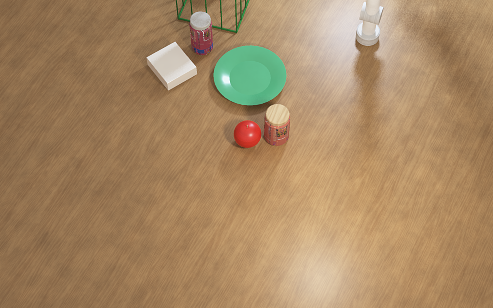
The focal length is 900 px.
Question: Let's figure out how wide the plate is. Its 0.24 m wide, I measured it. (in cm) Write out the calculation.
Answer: Physical size = 24.0 cm (given)
There's nothing to calculate: the width is 24.0 cm.
